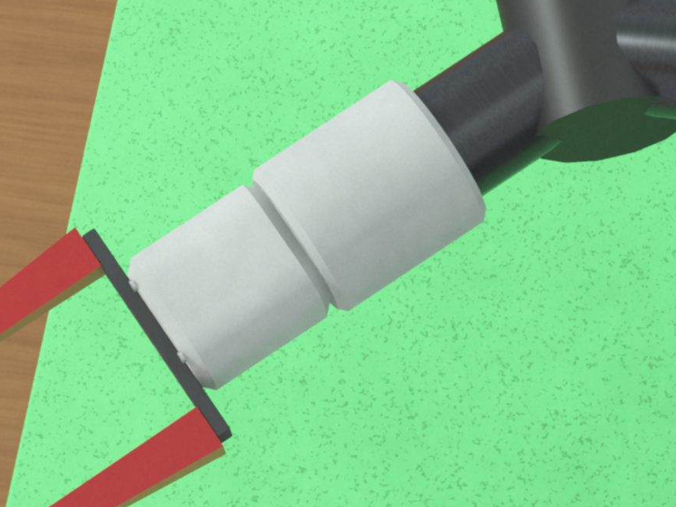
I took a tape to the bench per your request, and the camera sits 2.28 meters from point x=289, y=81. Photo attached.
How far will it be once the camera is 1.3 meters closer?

0.98 meters

